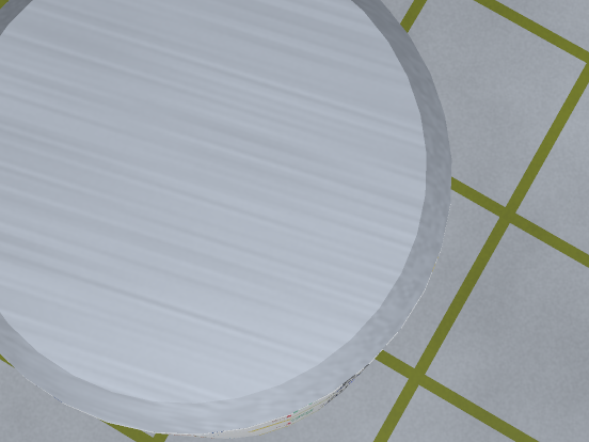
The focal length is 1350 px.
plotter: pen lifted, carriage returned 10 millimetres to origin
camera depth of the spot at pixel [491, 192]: 300 millimetres
